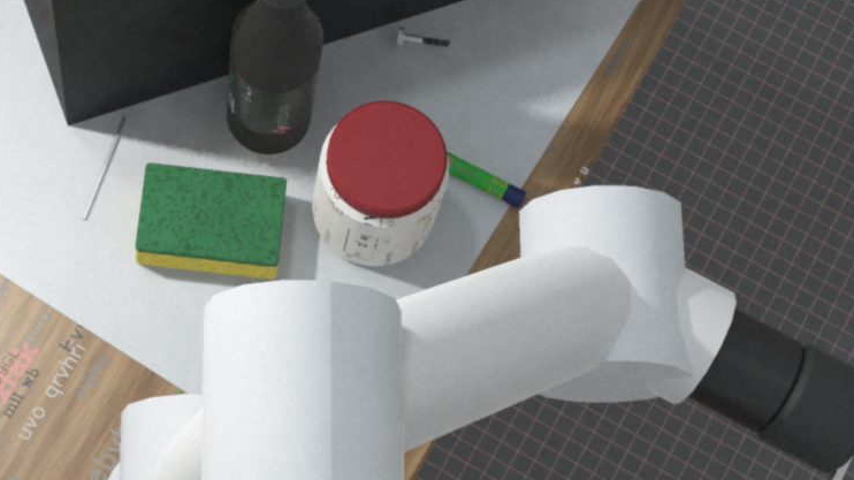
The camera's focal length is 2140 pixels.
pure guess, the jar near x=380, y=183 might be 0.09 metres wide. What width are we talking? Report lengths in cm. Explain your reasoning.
Distance from the camera ≈ 140.2 cm
Edge pixels: (317, 169), (442, 197)
Apparent size = √((442 − 317)² + (197 − 169)²) = 128 px
Real size = distance from the camera × apparent size / focal length = 140.2 × 128 / 2140 = 8.4 cm
